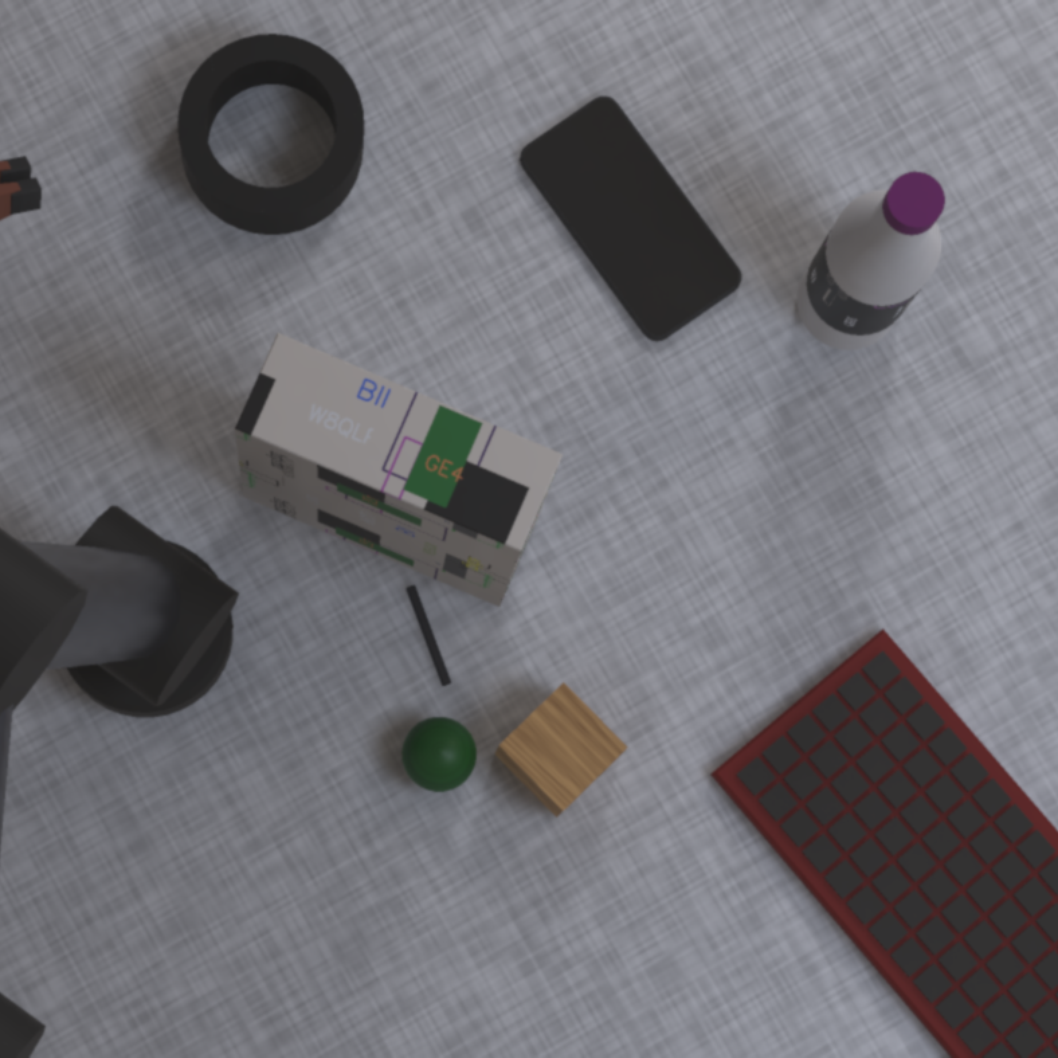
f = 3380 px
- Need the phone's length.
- around 0.14 m
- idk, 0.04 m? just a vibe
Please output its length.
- Maybe 0.14 m.
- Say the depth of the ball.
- Its depth is about 1.9 m.
